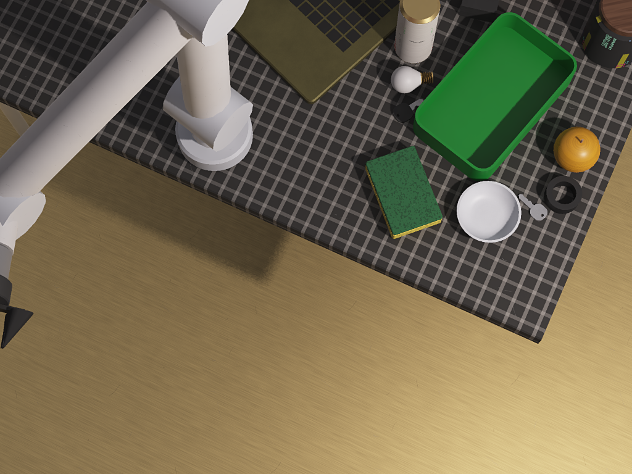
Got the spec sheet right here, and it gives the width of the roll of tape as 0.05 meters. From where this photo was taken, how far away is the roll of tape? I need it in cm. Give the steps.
Real span: about 5.0 cm (from the question)
Edges: (547, 186), (579, 202)
Apparent span = sqrt((579 - 547)^2 + (202 - 186)^2) = 36 px
Focal length: about 1200 px
Distance from the camera = focal length * real span / apparent span = 1200 * 5.0 / 36 = 166.7 cm
